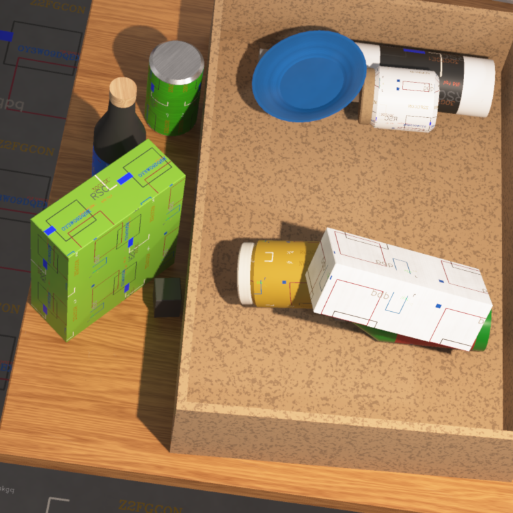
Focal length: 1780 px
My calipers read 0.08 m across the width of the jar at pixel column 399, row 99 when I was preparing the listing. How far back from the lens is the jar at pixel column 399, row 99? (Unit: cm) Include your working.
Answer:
Actual size ≈ 8.0 cm (from the question)
Opposite edges: (359, 95), (437, 102)
Size in the image = √((437 − 359)² + (102 − 95)²) = 78 px
Distance = focal length × actual size ÷ size in the image = 1780 × 8.0 ÷ 78 = 182.6 cm
